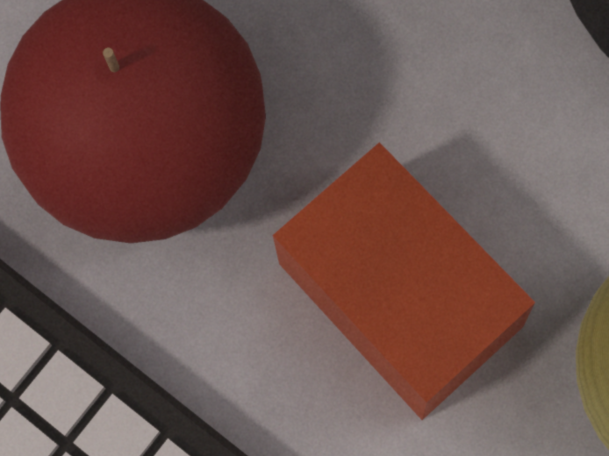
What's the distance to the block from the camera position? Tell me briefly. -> 0.39 m, roughly.
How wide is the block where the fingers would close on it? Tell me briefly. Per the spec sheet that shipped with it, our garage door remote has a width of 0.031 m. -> Roughly 0.061 m.
